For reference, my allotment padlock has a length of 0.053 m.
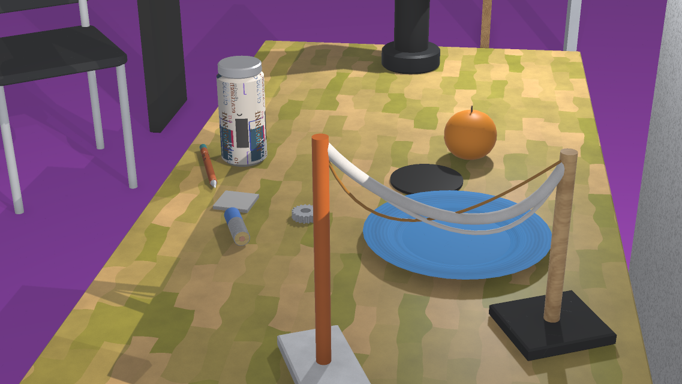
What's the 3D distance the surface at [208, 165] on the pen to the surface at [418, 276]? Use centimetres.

41.4 centimeters

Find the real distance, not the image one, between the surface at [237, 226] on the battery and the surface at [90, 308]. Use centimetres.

22.3 centimeters

